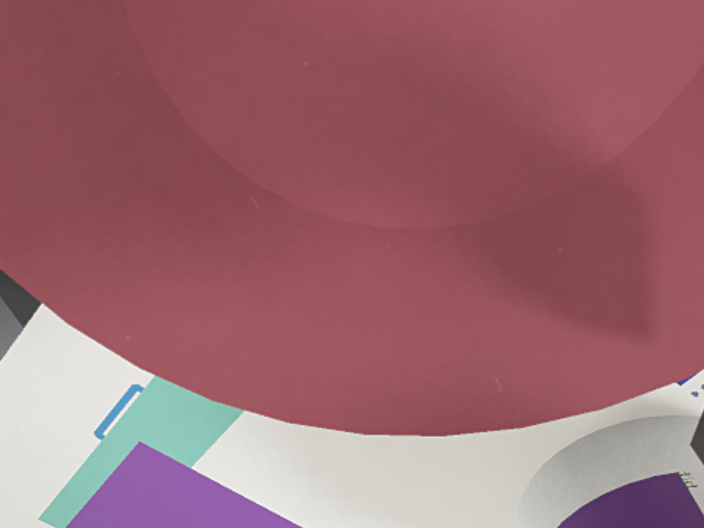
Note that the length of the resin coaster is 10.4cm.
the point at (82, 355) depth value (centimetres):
13.2
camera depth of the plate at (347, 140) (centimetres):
10.6
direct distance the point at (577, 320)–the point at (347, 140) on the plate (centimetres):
5.1
